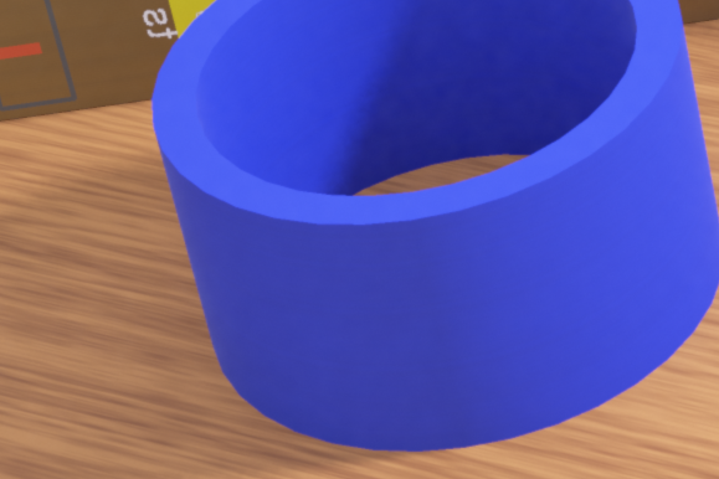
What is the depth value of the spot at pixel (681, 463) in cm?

roughly 77.4 cm

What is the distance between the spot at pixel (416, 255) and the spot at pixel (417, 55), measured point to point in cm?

roughly 8.5 cm

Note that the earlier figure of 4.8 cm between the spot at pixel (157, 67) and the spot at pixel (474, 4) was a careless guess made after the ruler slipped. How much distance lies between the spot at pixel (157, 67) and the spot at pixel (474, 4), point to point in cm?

roughly 7.8 cm

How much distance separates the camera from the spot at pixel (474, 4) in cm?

roughly 83.4 cm

